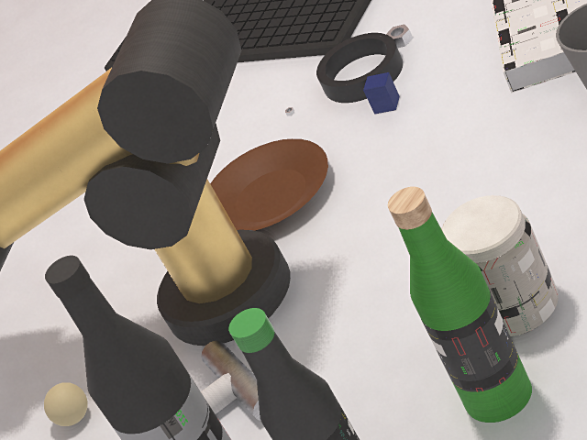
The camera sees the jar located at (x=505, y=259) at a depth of 128.1 cm.
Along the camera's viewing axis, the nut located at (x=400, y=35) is 175.1 cm out.
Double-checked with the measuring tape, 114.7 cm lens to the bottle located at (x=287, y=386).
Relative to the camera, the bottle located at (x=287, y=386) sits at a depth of 114.7 cm.
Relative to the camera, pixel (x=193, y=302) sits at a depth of 149.8 cm.
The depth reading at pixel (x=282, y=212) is 160.4 cm.
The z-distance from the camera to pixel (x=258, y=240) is 153.2 cm.
